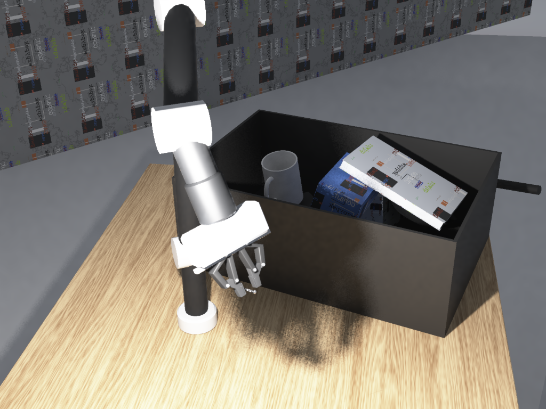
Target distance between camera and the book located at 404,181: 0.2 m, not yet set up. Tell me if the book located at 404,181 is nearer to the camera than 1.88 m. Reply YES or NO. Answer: YES
